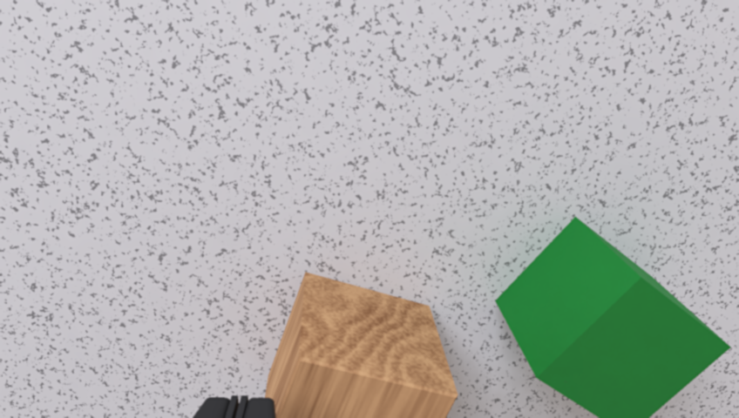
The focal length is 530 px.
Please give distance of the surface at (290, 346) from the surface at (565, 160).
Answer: 3.9 inches
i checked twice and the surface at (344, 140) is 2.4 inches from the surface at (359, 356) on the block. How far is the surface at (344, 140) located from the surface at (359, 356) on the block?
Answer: 2.4 inches
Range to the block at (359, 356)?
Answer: 5.5 inches
